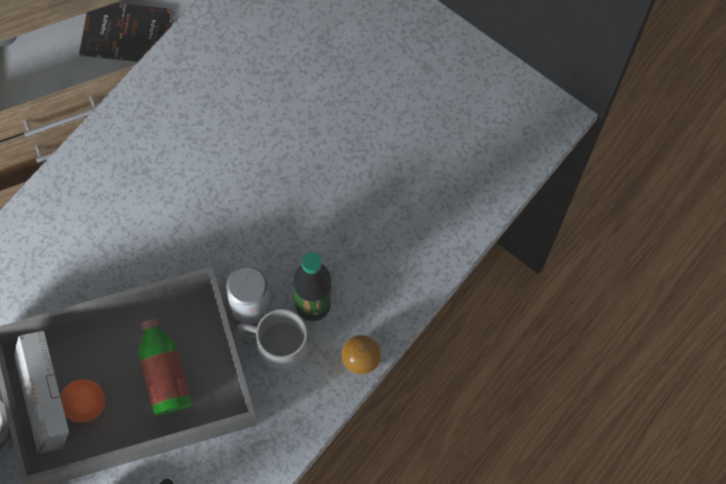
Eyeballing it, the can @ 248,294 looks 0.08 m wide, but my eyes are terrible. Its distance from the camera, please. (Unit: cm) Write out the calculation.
Actual size ≈ 6.3 cm
Edge pixels: (229, 297), (268, 292)
Size in the image = sqrt((268 - 229)^2 + (297 - 292)^2) = 39 px
Focal length ≈ 1580 px
Distance from the camera = focal length * actual size / size in the image = 1580 * 6.3 / 39 = 255.2 cm
